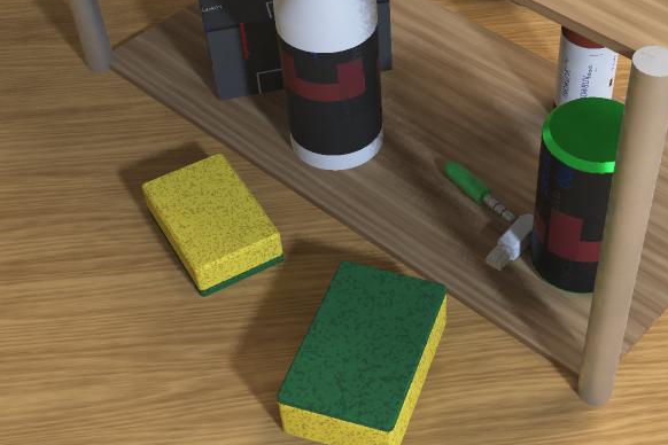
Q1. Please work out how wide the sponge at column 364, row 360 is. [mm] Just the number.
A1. 77

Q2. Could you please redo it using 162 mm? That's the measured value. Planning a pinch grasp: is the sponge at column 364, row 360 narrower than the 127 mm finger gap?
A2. no

